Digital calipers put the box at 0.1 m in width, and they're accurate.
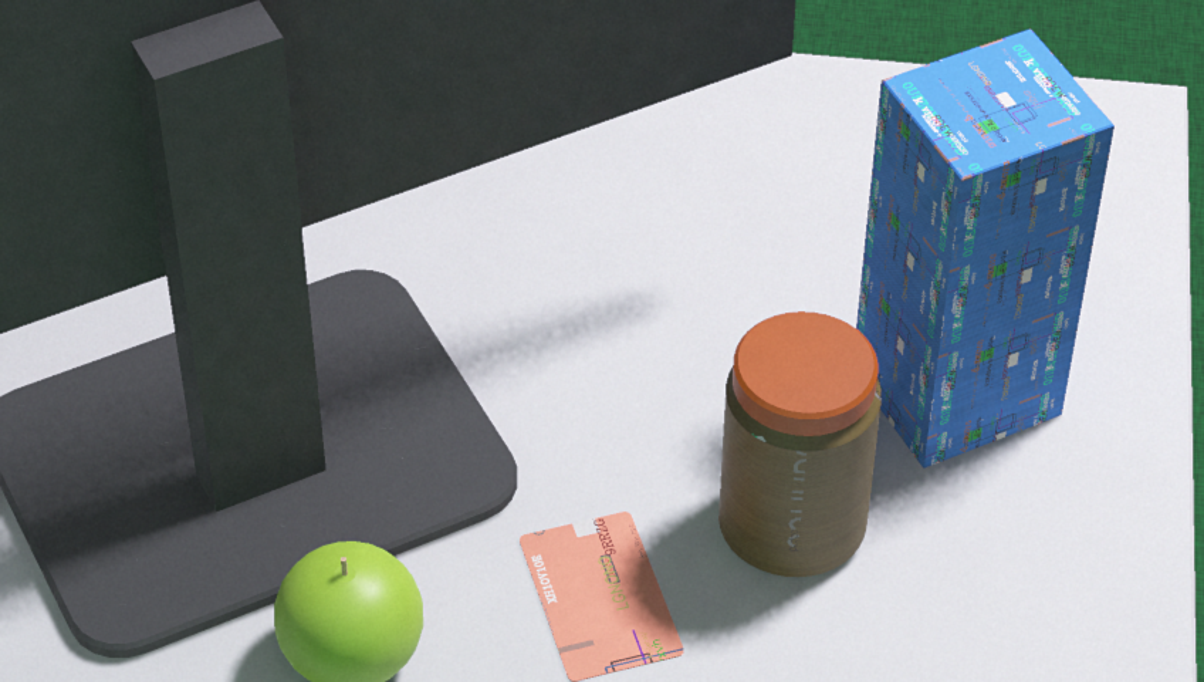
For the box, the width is 0.1 m.
